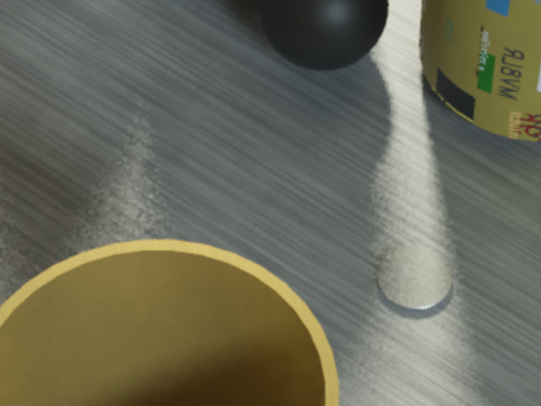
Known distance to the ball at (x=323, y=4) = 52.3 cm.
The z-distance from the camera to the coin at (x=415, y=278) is 50.7 cm.
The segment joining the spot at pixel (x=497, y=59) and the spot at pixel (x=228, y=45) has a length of 8.5 cm.
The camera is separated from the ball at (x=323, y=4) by 52.3 cm.
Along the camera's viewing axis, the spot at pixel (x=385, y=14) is 53.5 cm out.
